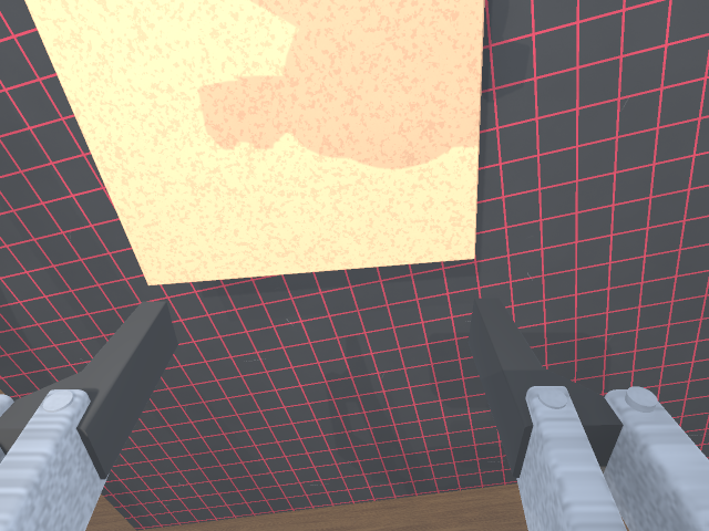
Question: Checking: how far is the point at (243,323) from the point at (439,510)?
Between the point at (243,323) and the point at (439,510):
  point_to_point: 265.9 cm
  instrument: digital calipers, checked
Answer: 265.9 cm

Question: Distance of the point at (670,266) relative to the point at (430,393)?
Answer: about 29.9 cm

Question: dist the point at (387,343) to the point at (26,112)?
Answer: about 41.6 cm

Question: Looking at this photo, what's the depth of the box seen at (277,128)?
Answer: about 29.3 cm

